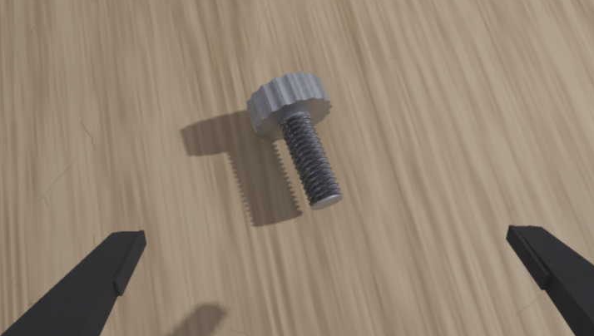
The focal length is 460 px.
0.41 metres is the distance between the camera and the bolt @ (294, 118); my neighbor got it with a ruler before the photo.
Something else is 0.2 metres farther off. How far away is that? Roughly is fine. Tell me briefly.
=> It works out to 0.61 metres.
